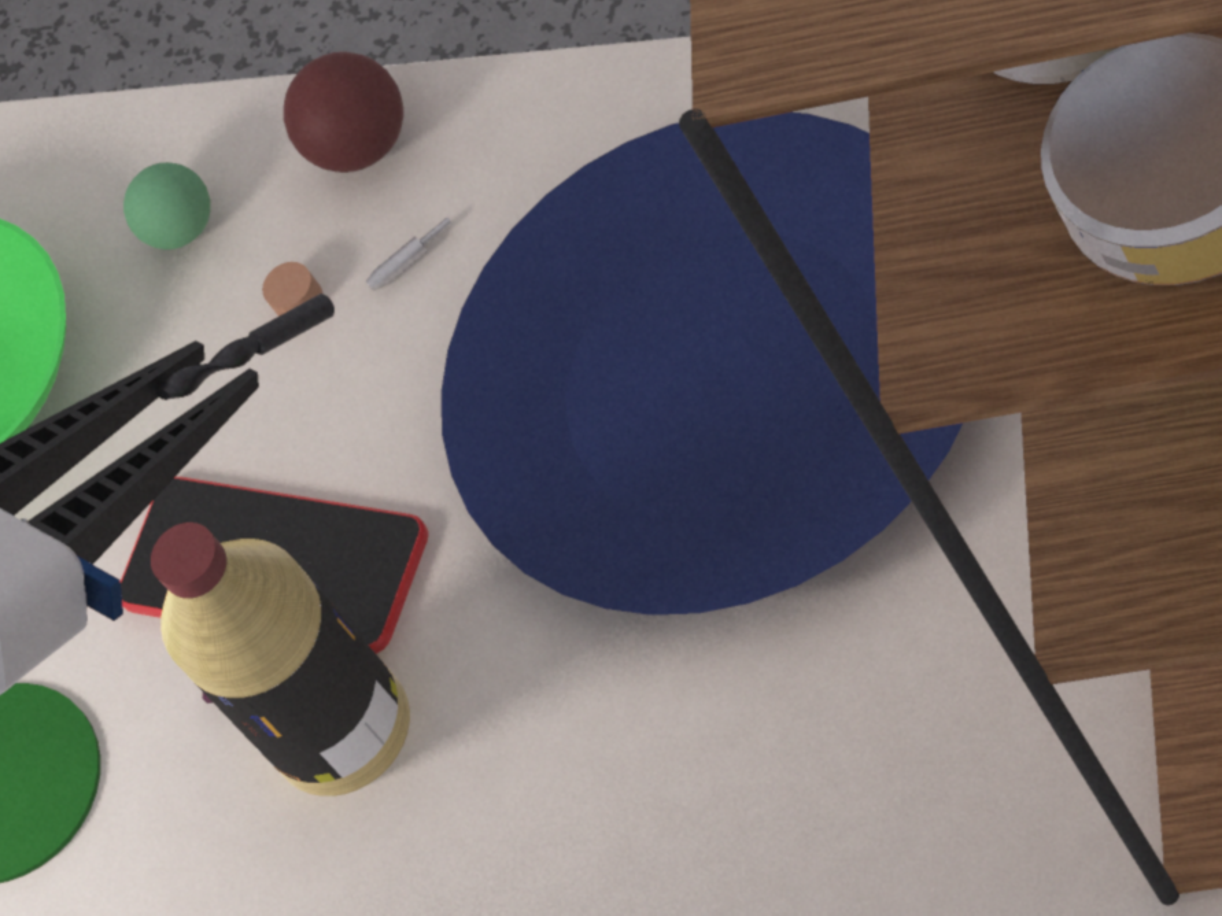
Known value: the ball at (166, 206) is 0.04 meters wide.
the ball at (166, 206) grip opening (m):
0.04
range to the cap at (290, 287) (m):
2.21
